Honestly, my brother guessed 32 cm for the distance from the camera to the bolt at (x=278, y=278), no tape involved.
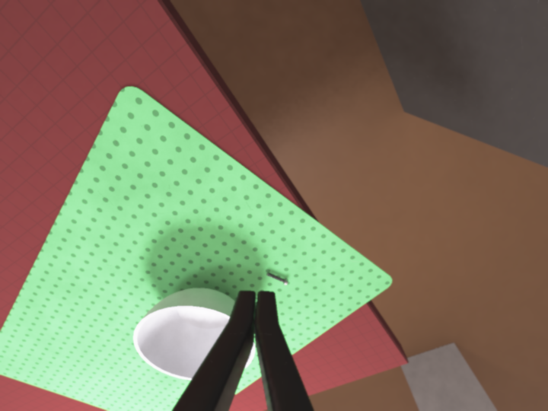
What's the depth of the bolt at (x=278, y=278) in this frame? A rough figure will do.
That's 27 cm.
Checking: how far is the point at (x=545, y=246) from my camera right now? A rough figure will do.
Roughly 128 cm from the viewpoint.
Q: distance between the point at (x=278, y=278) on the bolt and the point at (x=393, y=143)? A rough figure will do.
My estimate is 96 cm.
